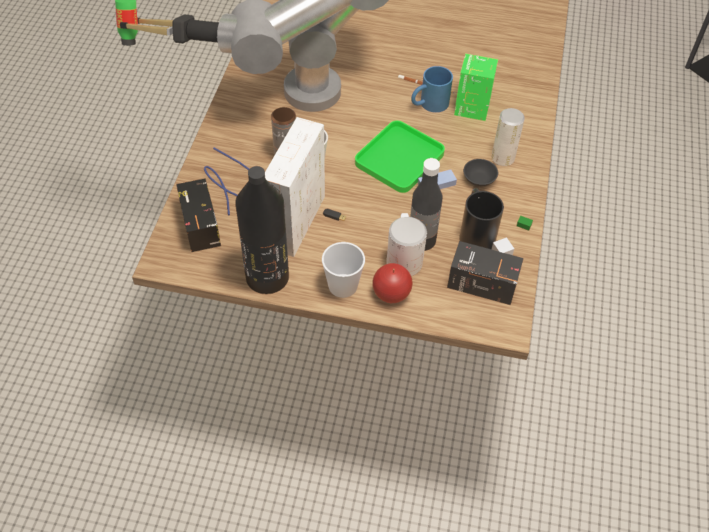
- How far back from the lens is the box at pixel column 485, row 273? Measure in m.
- 1.7m
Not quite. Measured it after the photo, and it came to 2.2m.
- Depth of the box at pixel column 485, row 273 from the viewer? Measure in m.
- 2.2m
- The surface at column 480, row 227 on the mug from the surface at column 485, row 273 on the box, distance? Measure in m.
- 0.14m
